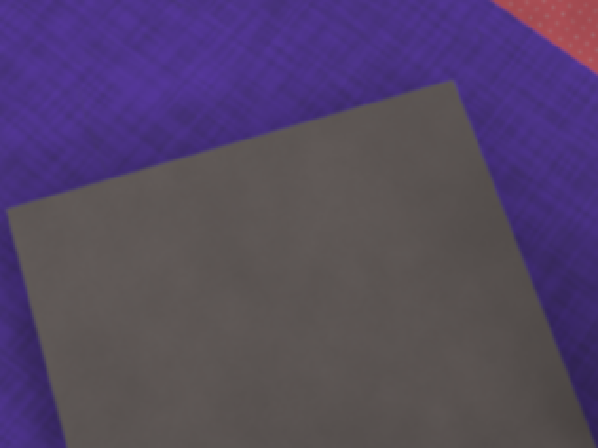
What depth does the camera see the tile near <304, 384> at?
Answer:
around 182 millimetres
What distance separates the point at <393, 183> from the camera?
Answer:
around 193 millimetres
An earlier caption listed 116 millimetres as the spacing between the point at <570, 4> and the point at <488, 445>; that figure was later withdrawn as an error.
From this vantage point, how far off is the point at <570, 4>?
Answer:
around 1203 millimetres
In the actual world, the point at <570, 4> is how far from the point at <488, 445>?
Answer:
around 1146 millimetres
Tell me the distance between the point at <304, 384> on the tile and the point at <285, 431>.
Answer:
around 11 millimetres
